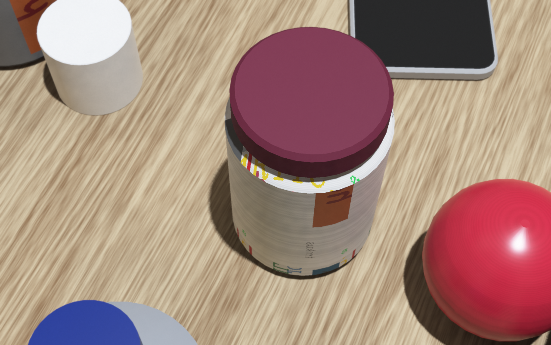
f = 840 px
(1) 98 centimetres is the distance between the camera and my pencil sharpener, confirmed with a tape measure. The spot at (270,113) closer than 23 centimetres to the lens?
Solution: No.
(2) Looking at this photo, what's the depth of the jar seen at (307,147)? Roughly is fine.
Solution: 29 centimetres.
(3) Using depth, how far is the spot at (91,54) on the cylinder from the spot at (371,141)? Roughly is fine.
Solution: 16 centimetres.
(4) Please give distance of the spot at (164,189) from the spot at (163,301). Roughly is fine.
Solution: 6 centimetres.
